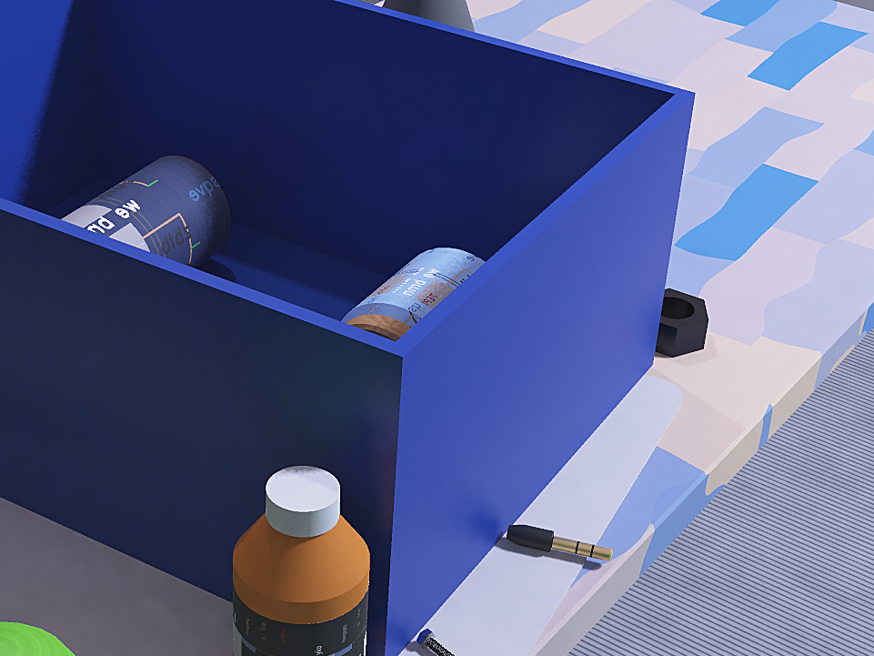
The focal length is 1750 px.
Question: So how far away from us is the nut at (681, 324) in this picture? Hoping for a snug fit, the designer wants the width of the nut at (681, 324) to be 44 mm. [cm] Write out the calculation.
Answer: Actual size ≈ 2.9 cm
Opposite edges: (659, 321), (707, 328)
Apparent size = sqrt((707 - 659)^2 + (328 - 321)^2) = 49 px
Depth = focal length * actual size / apparent size = 1750 * 2.9 / 49 = 103.6 cm
